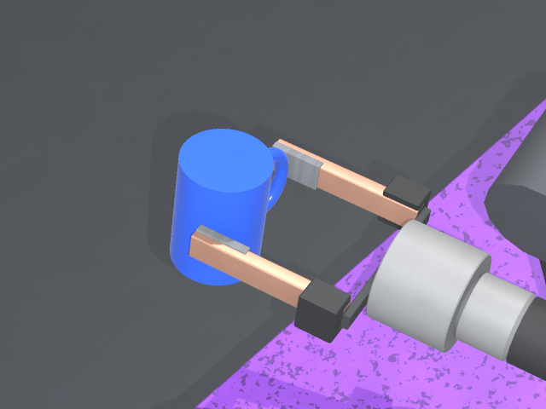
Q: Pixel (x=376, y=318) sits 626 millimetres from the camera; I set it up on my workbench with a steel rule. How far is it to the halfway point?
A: 313 millimetres
